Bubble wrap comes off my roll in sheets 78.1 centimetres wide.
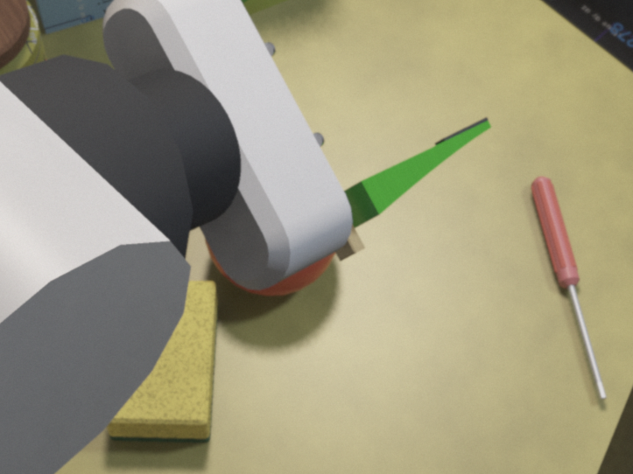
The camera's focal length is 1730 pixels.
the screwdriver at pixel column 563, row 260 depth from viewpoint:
100.4 centimetres
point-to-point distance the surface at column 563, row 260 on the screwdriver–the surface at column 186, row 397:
23.4 centimetres
